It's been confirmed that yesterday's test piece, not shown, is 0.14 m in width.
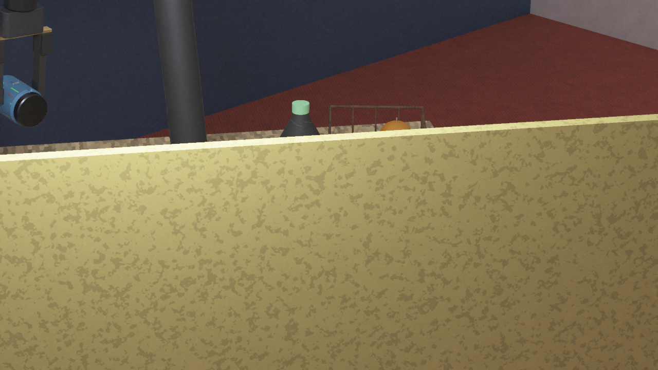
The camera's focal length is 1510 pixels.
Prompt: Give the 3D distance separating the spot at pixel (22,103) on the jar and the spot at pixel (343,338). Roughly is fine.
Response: It's about 1 m.

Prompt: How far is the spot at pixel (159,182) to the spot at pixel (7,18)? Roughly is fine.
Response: That's roughly 0.9 m.

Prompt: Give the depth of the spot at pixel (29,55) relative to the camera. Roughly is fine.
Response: It's 5 m away.

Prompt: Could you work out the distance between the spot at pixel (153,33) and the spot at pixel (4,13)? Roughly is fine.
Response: Just about 2.7 m.

